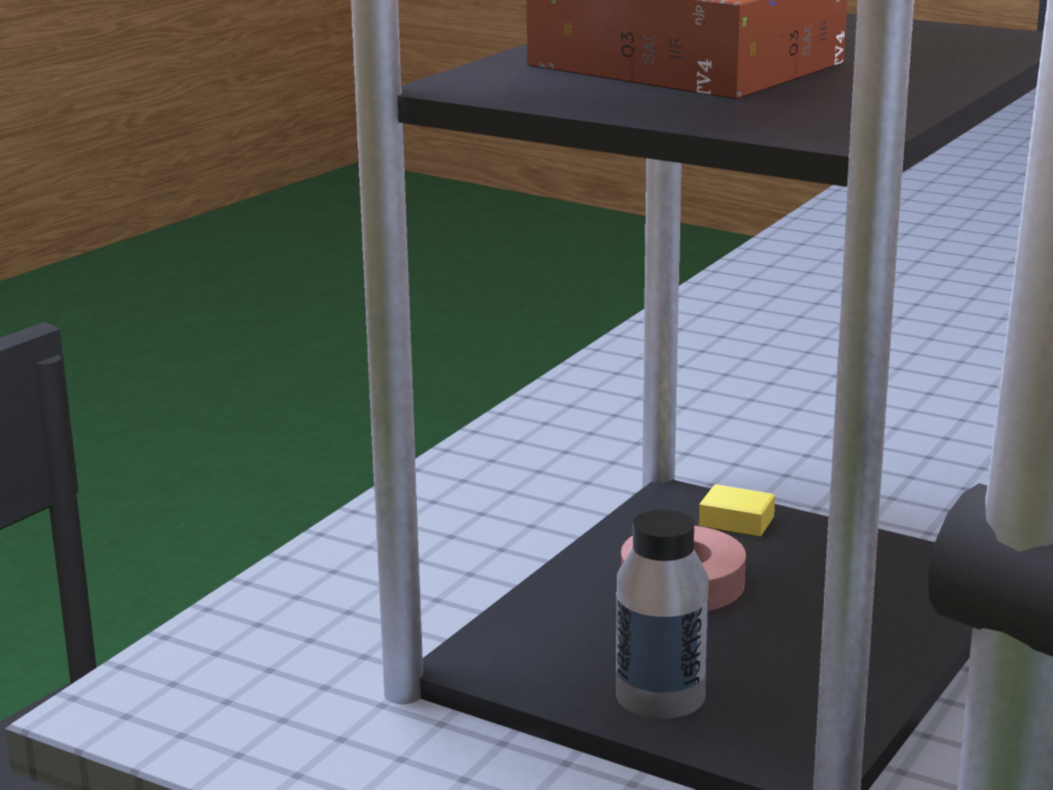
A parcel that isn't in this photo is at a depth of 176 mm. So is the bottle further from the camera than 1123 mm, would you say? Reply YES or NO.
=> NO
